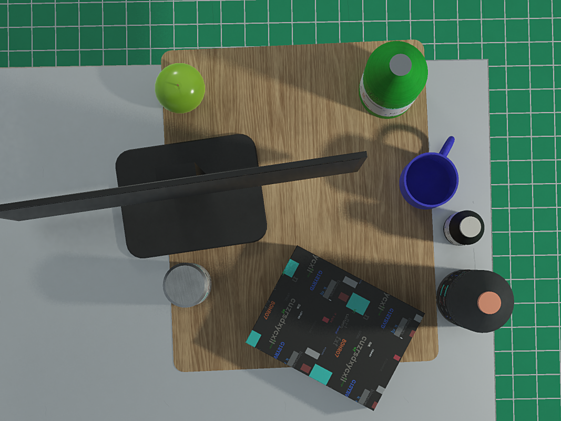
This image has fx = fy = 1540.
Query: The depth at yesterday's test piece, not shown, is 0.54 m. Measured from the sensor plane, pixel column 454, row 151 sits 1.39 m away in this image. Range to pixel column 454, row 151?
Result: 1.39 m
